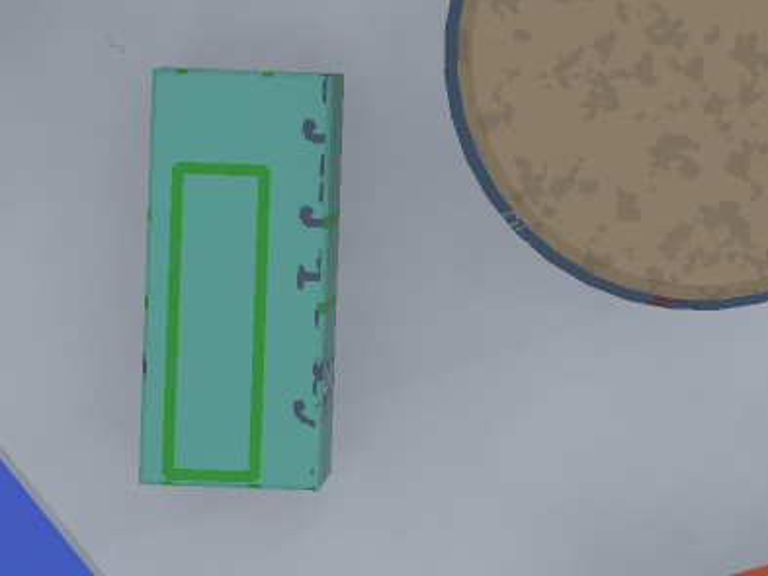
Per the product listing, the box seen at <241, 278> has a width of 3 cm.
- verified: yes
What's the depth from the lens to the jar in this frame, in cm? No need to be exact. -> 39
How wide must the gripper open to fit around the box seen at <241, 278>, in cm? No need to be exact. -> 3
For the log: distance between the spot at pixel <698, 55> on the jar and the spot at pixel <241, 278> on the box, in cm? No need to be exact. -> 14
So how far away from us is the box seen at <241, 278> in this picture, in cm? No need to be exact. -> 51
